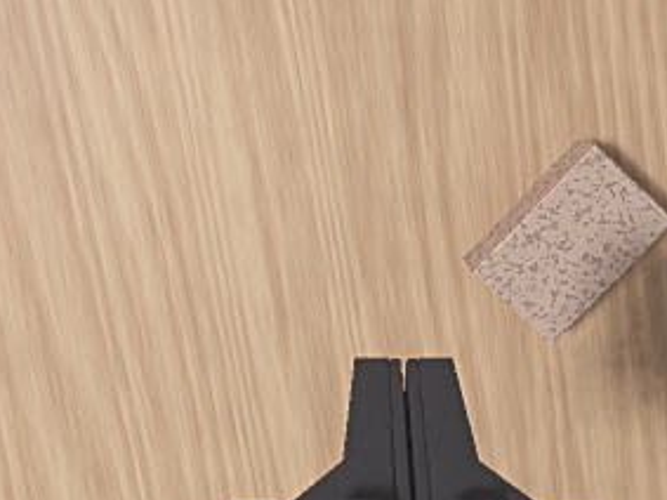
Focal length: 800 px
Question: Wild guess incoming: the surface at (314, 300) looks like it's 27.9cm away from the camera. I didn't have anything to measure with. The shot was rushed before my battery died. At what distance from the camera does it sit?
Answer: 31.5cm.

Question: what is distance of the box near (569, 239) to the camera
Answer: 28.9cm.

